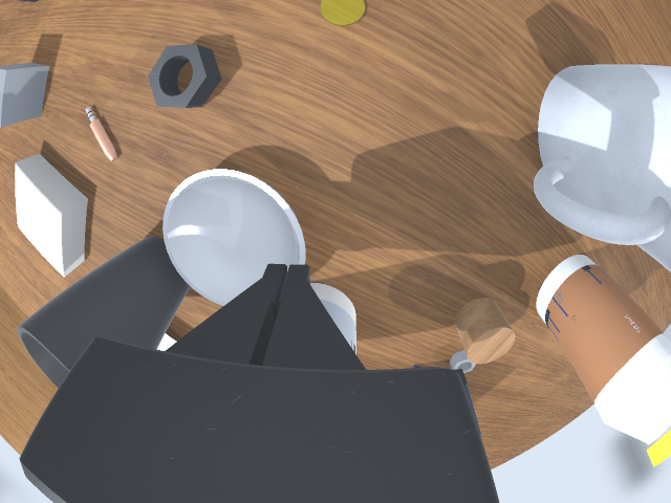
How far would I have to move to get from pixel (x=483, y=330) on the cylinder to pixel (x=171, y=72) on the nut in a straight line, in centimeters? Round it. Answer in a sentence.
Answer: A string stretched from pixel (x=483, y=330) on the cylinder to pixel (x=171, y=72) on the nut would measure 23 cm.
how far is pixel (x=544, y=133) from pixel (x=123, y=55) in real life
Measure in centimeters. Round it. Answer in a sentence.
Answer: In the real scene, pixel (x=123, y=55) and pixel (x=544, y=133) are separated by 25 cm, point to point.
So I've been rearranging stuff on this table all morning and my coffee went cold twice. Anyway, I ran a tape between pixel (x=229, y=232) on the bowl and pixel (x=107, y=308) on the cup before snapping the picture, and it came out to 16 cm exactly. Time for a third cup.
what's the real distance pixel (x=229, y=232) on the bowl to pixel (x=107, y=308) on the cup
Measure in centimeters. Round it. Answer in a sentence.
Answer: A string stretched from pixel (x=229, y=232) on the bowl to pixel (x=107, y=308) on the cup would measure 16 cm.
